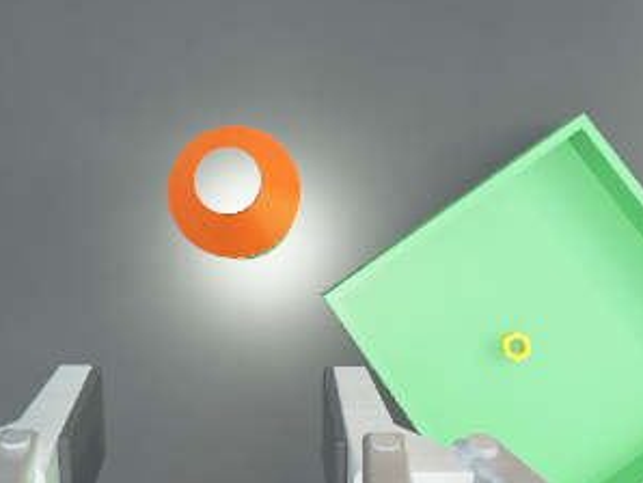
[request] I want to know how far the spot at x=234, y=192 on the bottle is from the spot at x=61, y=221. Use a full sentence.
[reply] A string stretched from the spot at x=234, y=192 on the bottle to the spot at x=61, y=221 would measure 21.3 cm.
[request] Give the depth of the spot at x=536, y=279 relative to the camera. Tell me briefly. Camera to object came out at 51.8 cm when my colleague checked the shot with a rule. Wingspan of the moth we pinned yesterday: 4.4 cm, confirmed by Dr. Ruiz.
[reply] The depth of the spot at x=536, y=279 is 51.8 cm.
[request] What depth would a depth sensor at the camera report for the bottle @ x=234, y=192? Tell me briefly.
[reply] The depth of the bottle @ x=234, y=192 is 34 cm.
